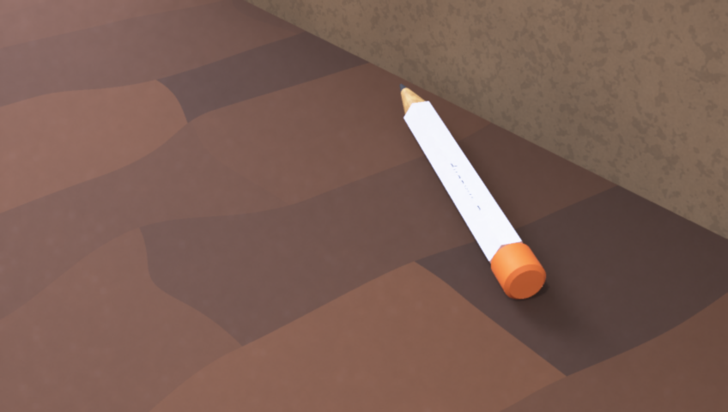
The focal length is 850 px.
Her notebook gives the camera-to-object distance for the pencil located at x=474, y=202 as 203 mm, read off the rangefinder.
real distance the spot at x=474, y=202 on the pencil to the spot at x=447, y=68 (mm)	67
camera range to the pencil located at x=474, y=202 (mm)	203
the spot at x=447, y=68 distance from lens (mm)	256
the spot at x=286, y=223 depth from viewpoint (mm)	212
